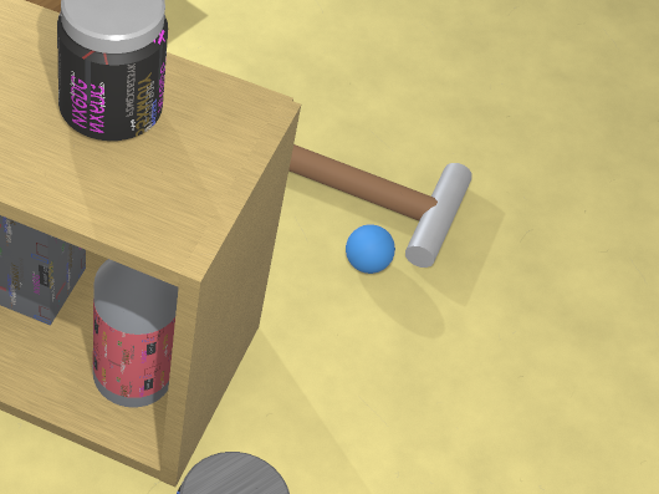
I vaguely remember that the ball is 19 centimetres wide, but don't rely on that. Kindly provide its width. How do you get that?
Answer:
Depth ≈ 113.5 cm
Endpoints: (353, 266), (387, 232)
Size in the image = √((387 − 353)² + (266 − 232)²) = 48 px
Focal length ≈ 1310 px
Actual size = depth × size in the image ÷ focal length = 113.5 × 48 ÷ 1310 = 4.2 cm
